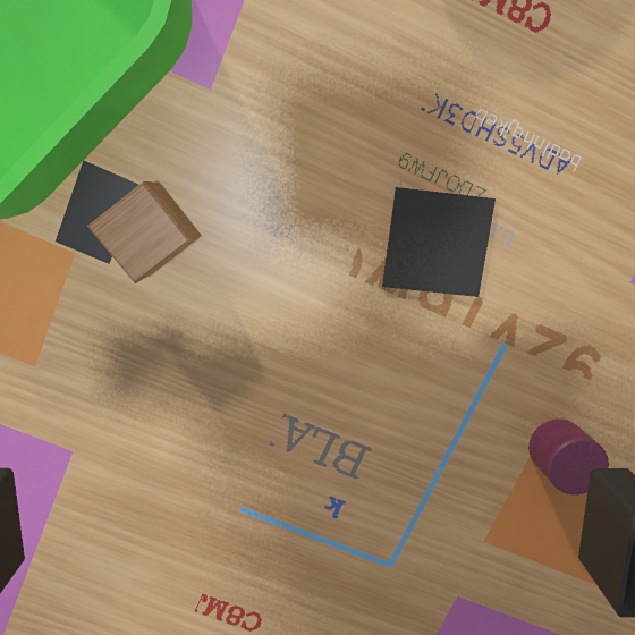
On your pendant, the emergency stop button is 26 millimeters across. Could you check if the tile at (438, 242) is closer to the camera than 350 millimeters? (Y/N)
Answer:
Y
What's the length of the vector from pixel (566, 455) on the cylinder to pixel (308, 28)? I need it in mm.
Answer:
about 244 millimeters
